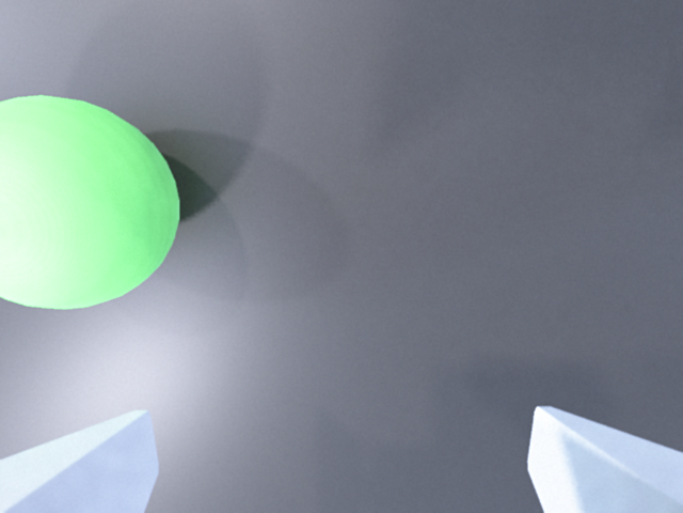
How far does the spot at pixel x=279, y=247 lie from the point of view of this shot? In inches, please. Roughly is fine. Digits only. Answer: 7
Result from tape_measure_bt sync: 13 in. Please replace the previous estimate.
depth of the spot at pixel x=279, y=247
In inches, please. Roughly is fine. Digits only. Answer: 13
